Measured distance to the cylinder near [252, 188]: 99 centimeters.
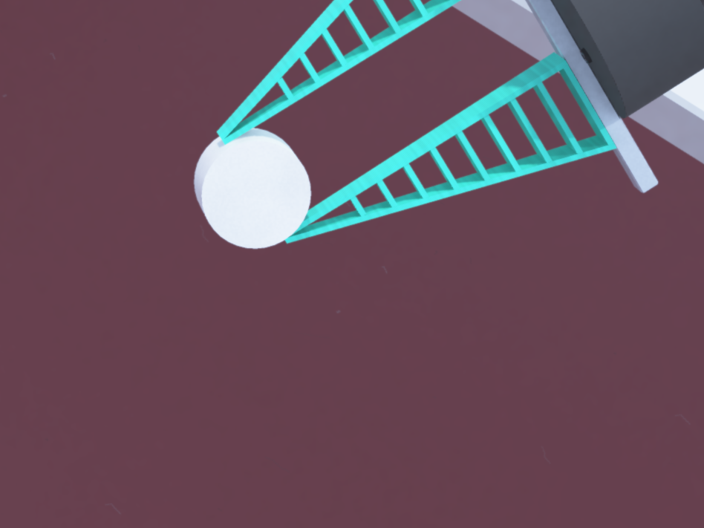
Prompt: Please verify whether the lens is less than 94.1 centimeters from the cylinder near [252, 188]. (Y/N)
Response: N.

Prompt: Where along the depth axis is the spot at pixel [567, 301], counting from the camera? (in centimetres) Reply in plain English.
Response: The camera is 193.6 centimeters from the spot at pixel [567, 301].

